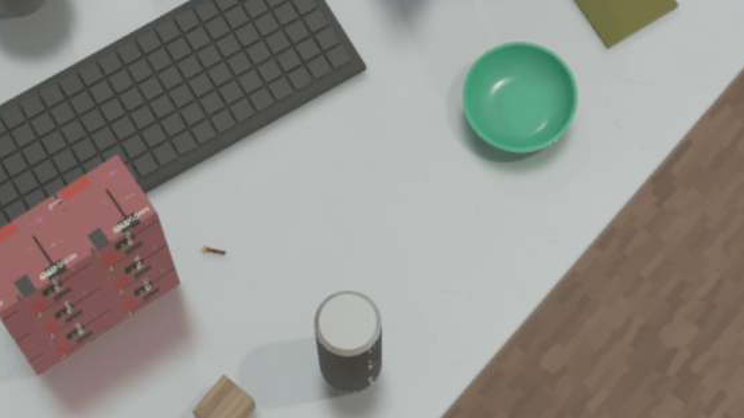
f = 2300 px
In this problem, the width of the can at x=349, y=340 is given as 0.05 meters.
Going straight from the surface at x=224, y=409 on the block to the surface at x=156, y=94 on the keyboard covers 0.28 meters.
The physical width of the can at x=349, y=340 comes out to 0.05 meters.
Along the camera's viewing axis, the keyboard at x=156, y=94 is 1.94 meters out.
